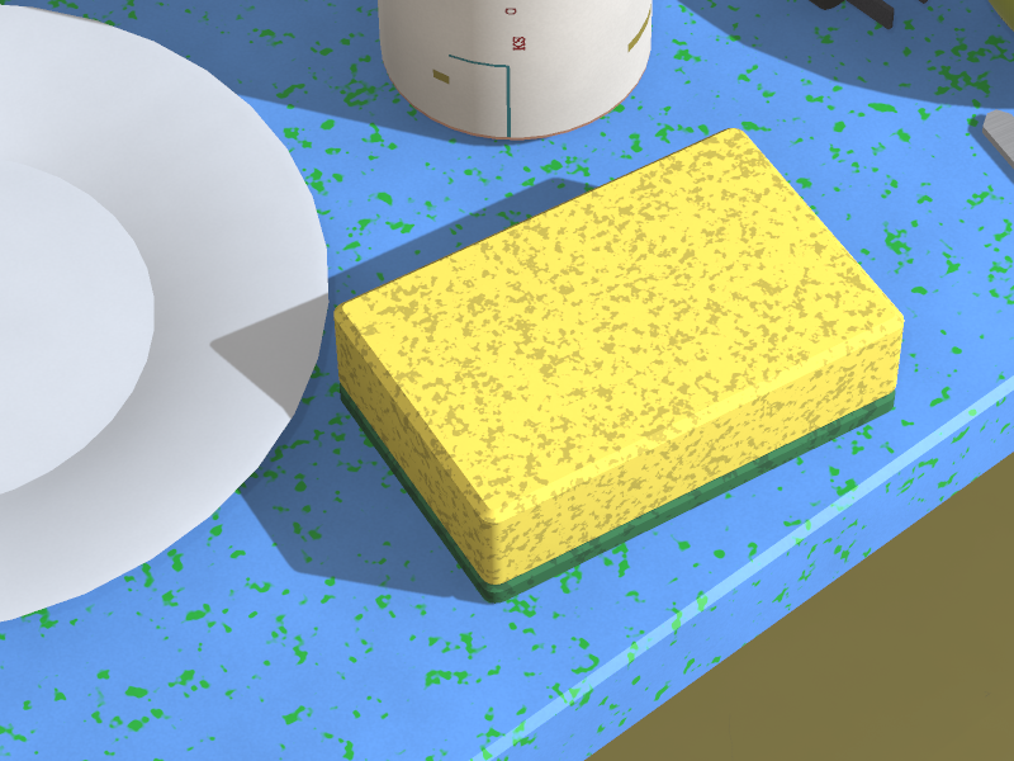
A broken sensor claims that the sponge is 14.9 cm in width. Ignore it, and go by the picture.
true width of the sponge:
7.4 cm
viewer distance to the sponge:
74.9 cm
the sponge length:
11.1 cm
